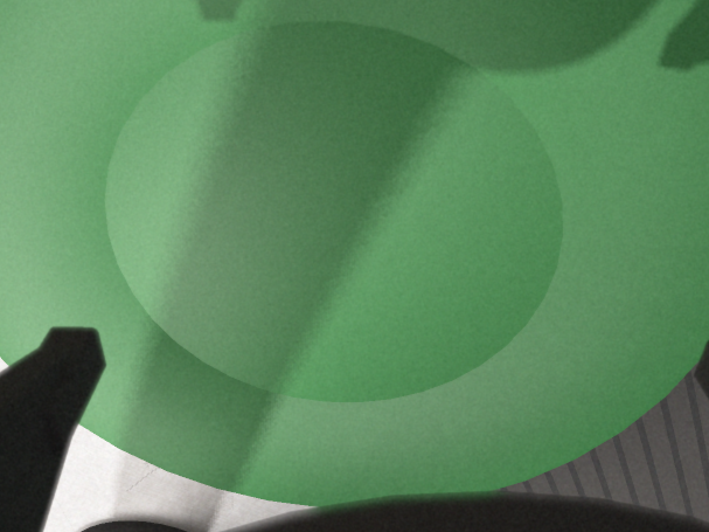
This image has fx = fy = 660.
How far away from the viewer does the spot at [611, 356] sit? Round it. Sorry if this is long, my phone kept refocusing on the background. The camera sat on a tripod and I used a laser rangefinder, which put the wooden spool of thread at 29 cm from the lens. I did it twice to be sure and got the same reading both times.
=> 22 cm
